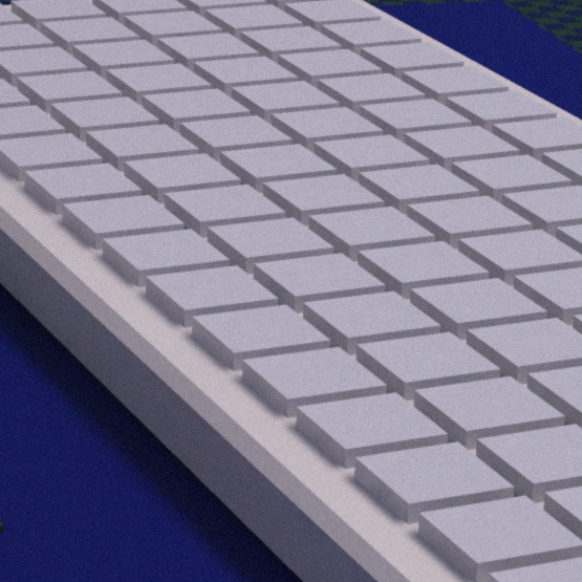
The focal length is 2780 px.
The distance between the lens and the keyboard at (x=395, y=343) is 42.3 cm.
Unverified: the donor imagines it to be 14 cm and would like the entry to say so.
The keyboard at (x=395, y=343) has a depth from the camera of 42.3 cm.
